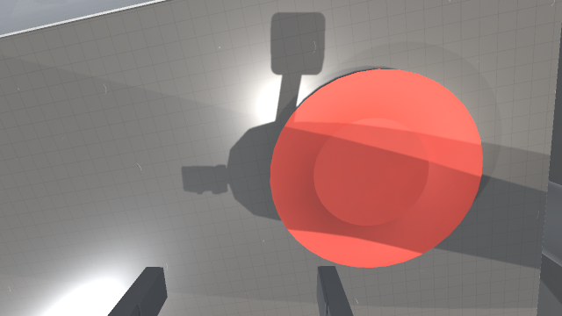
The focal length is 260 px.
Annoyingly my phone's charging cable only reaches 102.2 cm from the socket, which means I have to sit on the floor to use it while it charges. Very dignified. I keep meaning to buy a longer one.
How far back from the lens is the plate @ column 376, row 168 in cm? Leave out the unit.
24.4
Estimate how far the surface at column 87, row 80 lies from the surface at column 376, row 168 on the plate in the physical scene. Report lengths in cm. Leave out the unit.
27.4
